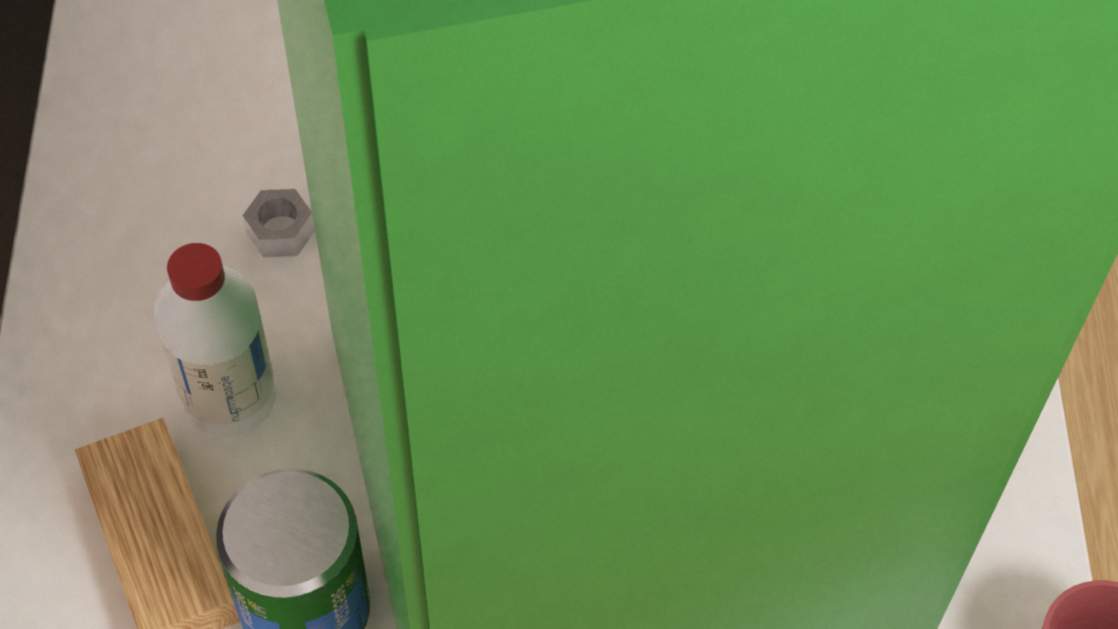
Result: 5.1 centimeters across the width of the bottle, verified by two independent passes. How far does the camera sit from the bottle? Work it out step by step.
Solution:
Real span ≈ 5.1 cm (from the question)
Opposite edges: (165, 353), (262, 325)
Span in pixels = sqrt((262 - 165)^2 + (353 - 325)^2) = 101 px
Focal length ≈ 1910 px
Depth = focal length * real span / span in pixels = 1910 * 5.1 / 101 = 96.4 cm
